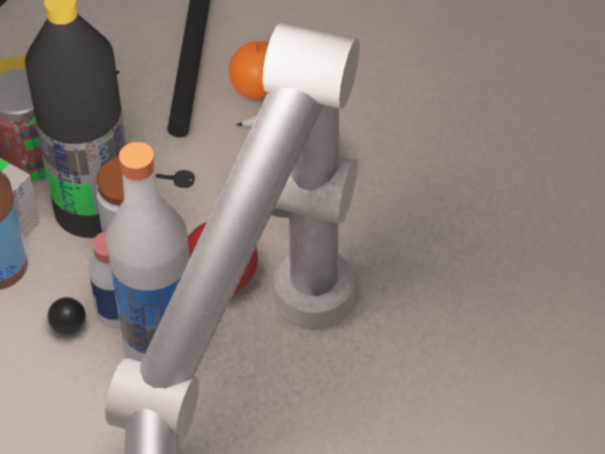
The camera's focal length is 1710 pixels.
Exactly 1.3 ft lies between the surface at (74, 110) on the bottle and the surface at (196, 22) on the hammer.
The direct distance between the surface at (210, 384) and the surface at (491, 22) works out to 2.1 ft.
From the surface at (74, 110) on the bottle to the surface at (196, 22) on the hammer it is 1.3 ft.
